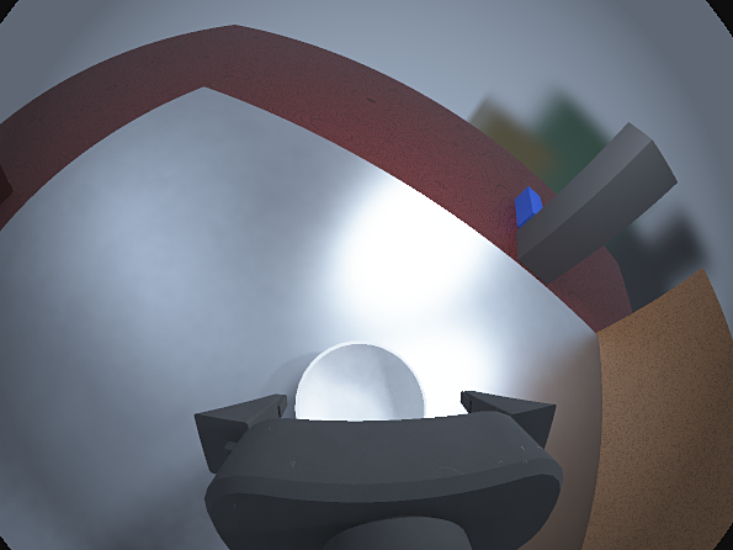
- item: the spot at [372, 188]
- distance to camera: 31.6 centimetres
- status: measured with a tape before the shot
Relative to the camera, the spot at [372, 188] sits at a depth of 31.6 centimetres.
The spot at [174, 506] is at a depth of 9.9 centimetres.
